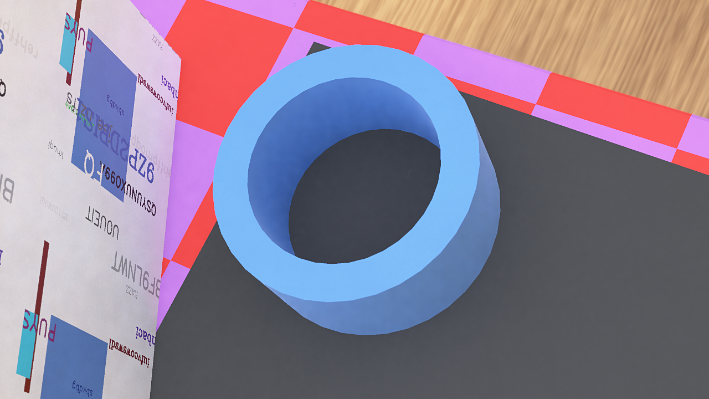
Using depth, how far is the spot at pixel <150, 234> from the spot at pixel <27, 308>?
9.9 centimetres

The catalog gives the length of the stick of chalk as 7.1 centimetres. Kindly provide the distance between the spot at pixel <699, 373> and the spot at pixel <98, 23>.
26.5 centimetres

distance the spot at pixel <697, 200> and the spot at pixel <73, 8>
24.9 centimetres

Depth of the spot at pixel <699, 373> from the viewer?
39.5 centimetres

